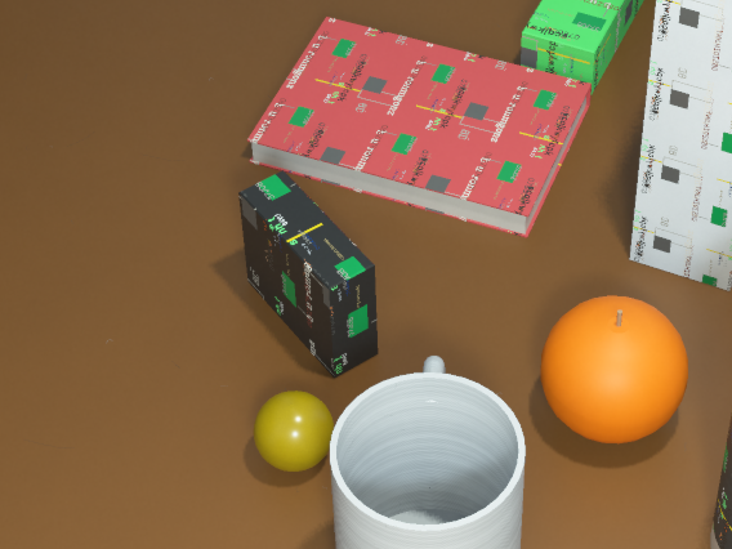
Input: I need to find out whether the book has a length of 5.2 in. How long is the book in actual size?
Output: Approx. 6.8 in
